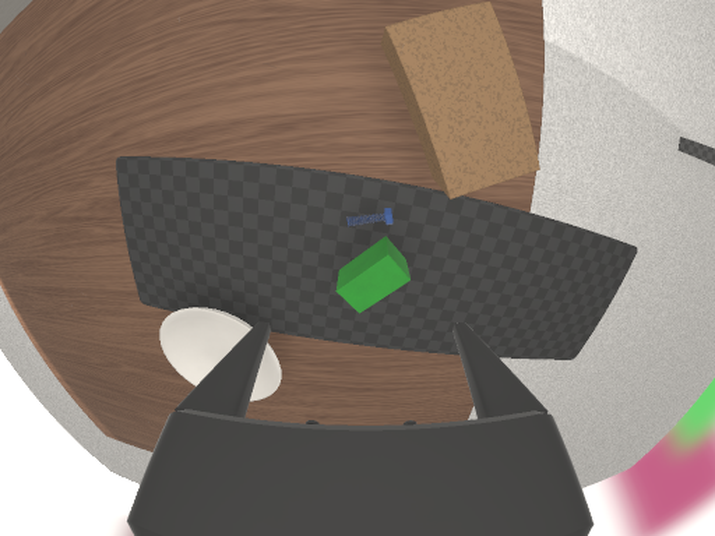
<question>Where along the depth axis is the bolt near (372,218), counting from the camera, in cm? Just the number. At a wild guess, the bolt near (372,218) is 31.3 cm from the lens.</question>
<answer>30</answer>
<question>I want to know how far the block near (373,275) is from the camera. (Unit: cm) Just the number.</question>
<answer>29.5</answer>
